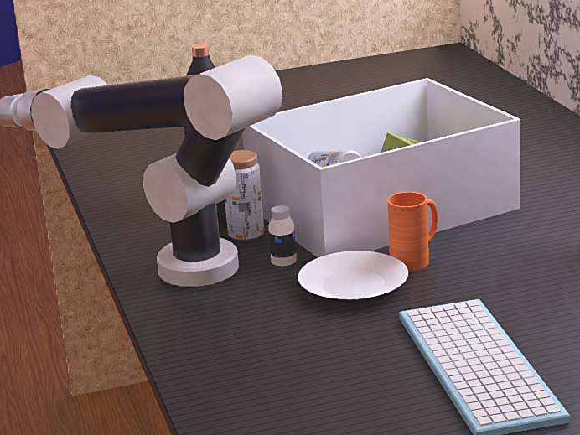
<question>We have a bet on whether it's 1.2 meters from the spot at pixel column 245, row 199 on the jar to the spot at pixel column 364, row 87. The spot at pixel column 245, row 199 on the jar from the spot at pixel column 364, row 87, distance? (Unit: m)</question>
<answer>0.87</answer>
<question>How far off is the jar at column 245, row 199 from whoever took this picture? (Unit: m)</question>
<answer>2.37</answer>
